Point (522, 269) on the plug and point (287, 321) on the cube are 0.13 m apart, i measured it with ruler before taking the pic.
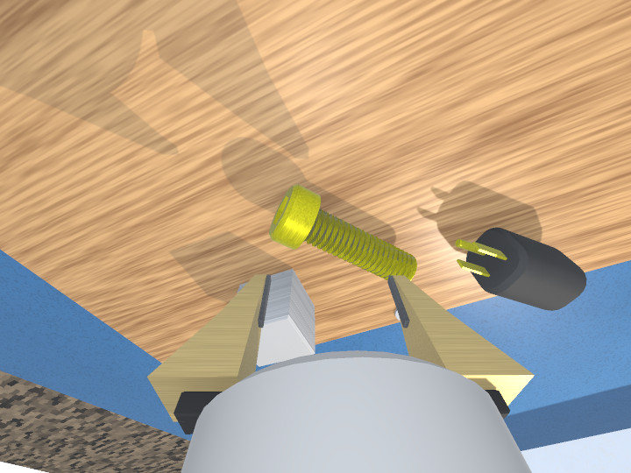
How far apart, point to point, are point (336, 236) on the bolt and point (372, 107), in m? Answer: About 0.066 m.
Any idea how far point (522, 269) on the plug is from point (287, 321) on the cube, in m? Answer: 0.13 m.
